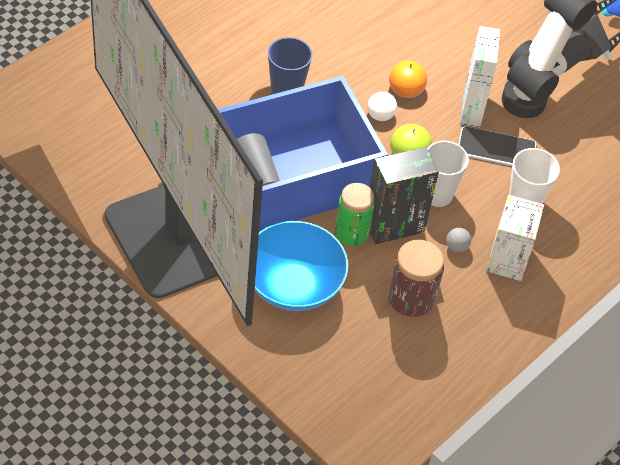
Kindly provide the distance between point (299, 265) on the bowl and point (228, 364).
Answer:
0.24 m
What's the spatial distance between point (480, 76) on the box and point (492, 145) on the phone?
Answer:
0.15 m
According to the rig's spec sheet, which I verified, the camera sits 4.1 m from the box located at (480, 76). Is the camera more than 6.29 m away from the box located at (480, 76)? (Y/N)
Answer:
N
